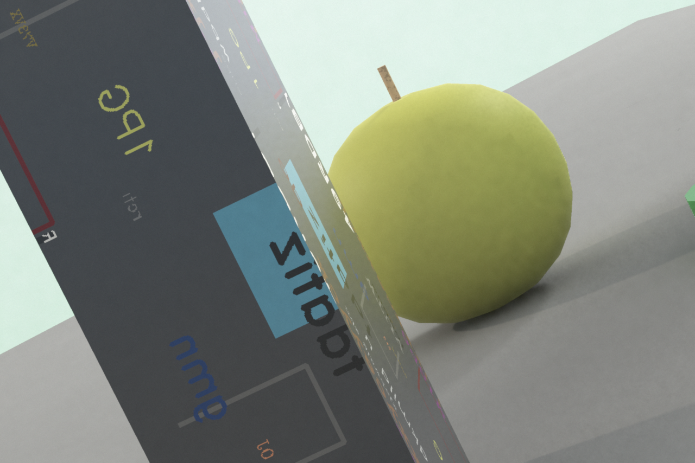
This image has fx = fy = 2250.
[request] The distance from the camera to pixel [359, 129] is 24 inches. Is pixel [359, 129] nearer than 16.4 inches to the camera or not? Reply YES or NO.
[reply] NO
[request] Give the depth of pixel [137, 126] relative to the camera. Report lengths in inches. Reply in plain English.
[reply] The depth is 14 inches.
